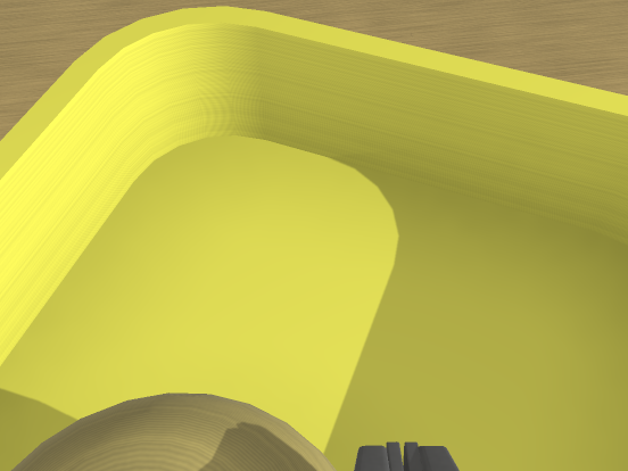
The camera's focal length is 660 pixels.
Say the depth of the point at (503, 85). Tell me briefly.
Approximately 16.3 cm.
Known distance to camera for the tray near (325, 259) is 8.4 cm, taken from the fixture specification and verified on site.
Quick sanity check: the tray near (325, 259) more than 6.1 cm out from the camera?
Yep
